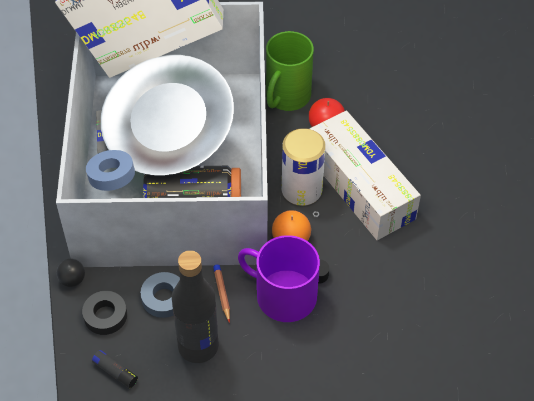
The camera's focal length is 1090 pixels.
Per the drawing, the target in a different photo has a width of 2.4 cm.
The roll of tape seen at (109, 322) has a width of 6 cm.
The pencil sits 165 cm from the camera.
